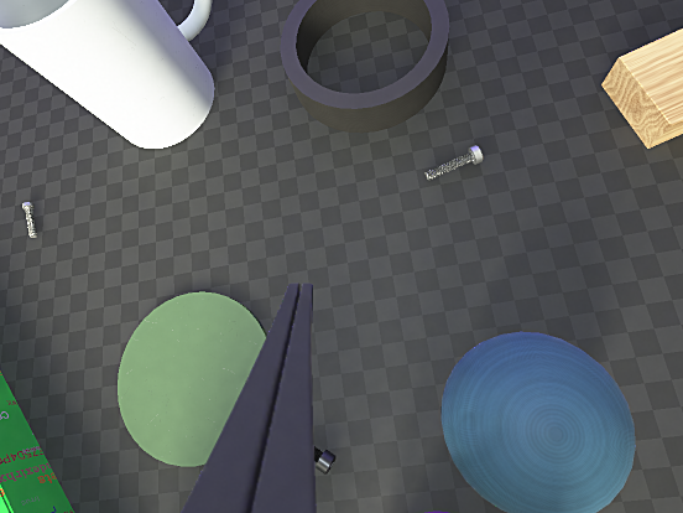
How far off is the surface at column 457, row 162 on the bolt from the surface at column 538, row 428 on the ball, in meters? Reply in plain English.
Around 0.136 meters.
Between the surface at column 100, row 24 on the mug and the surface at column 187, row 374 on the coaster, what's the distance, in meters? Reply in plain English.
I get 0.171 meters.
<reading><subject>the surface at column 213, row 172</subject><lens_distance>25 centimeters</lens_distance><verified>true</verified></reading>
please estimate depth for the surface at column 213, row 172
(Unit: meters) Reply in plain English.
That's given as 0.25 meters.
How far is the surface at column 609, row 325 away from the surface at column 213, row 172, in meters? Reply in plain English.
It comes to 0.224 meters.
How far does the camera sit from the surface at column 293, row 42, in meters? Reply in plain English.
That's 0.233 meters.
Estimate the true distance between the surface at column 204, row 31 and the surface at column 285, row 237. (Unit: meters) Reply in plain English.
0.16 meters
